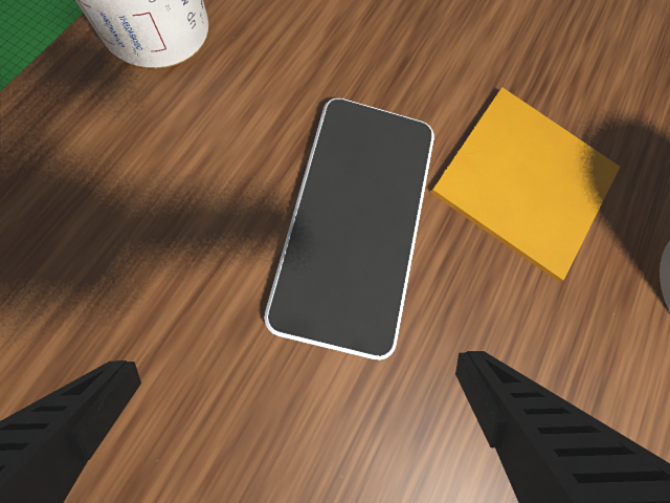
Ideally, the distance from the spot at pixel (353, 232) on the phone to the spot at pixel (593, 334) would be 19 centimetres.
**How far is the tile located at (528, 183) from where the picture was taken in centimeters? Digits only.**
22

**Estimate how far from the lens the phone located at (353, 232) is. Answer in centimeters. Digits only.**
19

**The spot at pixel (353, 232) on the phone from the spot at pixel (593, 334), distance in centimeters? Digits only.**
16

